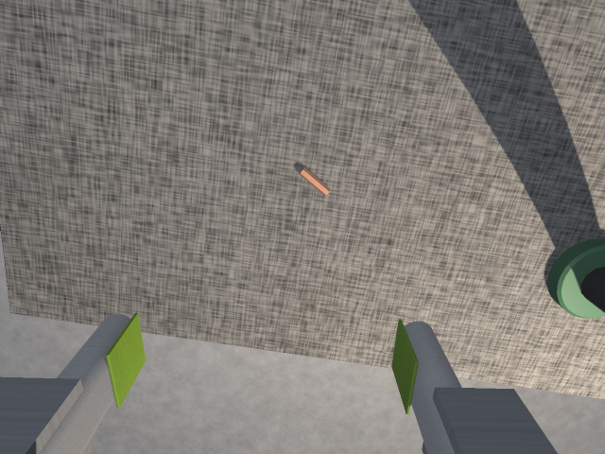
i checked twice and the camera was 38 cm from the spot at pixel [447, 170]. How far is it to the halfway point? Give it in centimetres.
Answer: 19
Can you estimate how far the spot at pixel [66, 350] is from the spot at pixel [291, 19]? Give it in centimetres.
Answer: 176.6
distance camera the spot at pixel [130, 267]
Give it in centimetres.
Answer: 42.1
